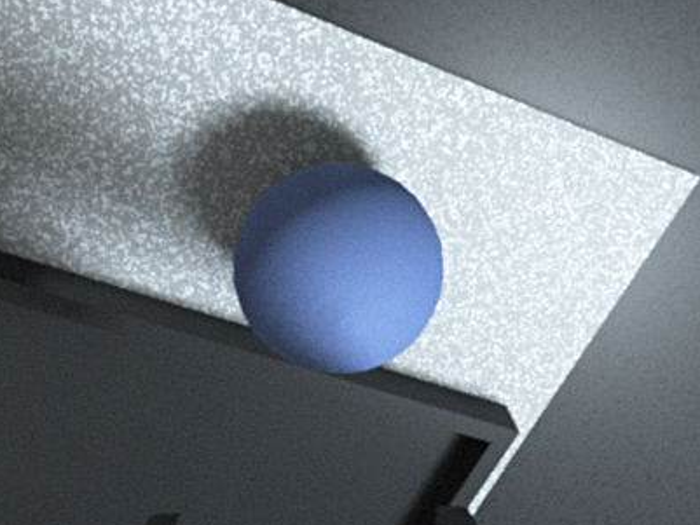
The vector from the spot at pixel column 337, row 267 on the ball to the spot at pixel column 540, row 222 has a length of 9 cm.
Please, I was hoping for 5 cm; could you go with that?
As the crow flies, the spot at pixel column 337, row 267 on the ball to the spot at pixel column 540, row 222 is 9 cm.
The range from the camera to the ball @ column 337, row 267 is 13 cm.
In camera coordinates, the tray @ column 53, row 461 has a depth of 21 cm.
